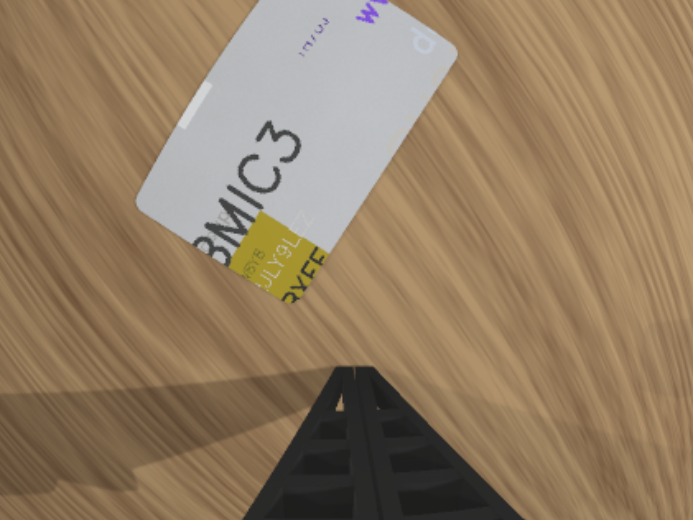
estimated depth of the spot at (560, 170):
4.6 inches
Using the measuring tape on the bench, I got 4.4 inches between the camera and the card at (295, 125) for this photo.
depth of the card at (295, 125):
4.4 inches
